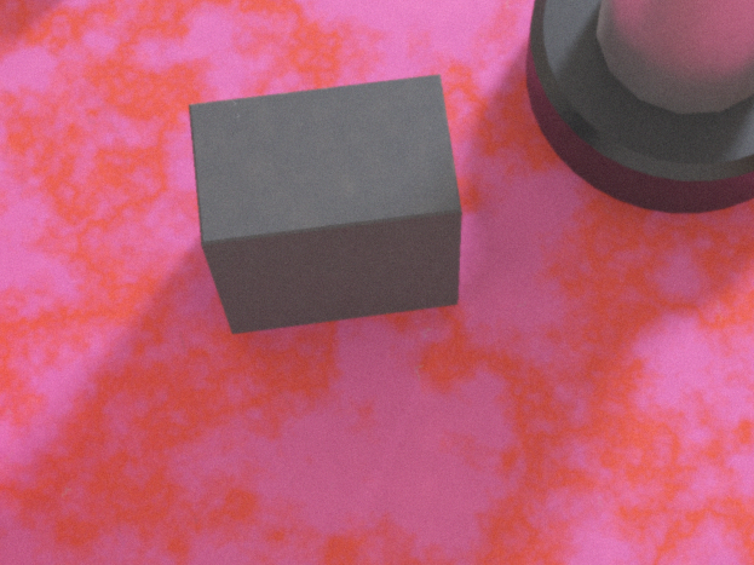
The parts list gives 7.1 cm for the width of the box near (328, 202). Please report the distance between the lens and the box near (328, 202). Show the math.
Physical size = 7.1 cm (as stated)
Edge pixels: (199, 220), (457, 189)
Size in pixels = √((457 - 199)² + (220 - 189)²) = 260 px
Focal length ≈ 1710 px
Distance from the camera = focal length · physical size / size in pixels = 1710 · 7.1 / 260 = 46.7 cm
